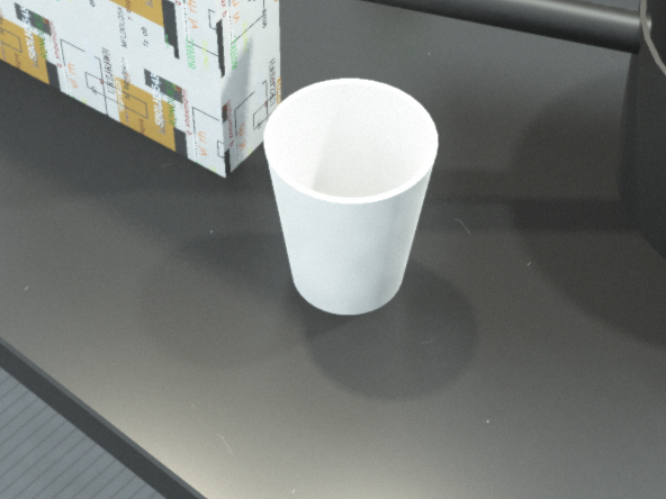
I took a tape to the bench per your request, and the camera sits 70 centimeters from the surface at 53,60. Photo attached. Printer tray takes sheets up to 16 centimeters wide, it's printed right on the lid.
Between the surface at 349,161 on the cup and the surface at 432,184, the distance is 6 centimeters.
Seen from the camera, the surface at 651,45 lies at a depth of 61 centimeters.
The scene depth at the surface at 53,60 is 70 centimeters.
